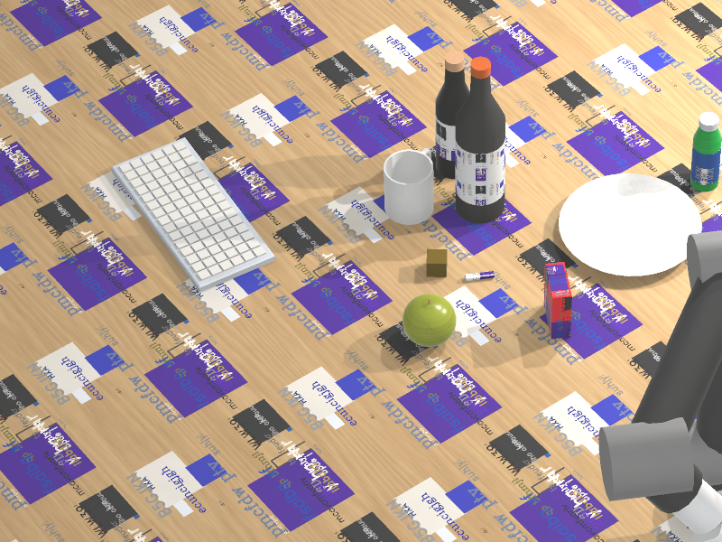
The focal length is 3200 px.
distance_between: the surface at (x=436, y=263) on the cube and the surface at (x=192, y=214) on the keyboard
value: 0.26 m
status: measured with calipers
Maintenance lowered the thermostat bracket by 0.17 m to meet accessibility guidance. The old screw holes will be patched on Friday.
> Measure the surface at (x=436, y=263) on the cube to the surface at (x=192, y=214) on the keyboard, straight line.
0.26 m
